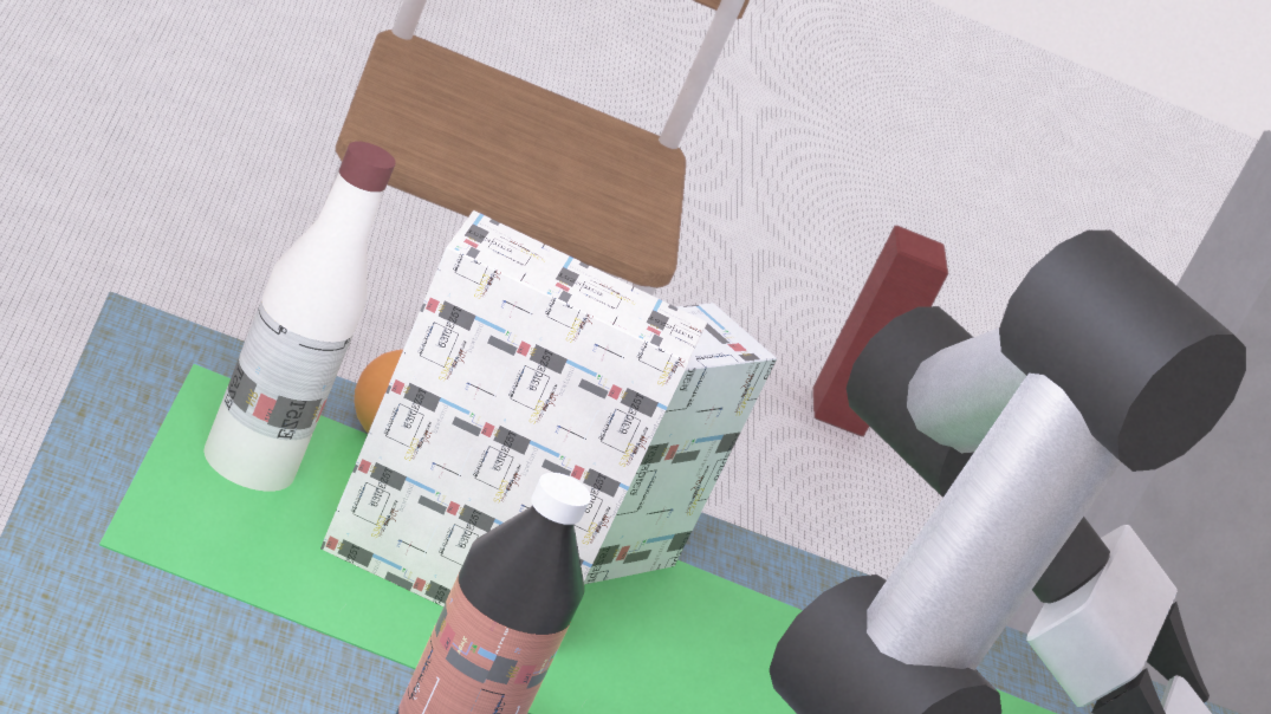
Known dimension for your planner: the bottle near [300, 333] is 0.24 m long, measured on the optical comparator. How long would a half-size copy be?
0.12 m
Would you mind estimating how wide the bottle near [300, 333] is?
About 0.06 m
